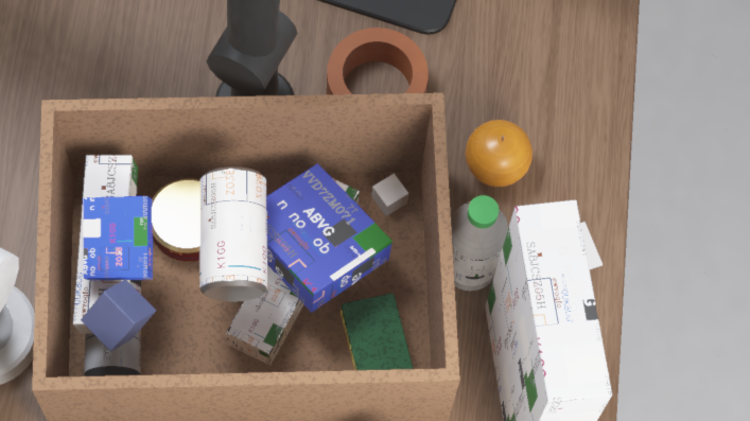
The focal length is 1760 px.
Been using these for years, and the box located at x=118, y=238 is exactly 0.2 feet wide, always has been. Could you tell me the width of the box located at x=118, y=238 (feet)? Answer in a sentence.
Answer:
The width of the box located at x=118, y=238 is 0.2 feet.
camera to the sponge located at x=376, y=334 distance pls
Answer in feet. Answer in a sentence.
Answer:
The camera sees the sponge located at x=376, y=334 at a depth of 5.3 feet.
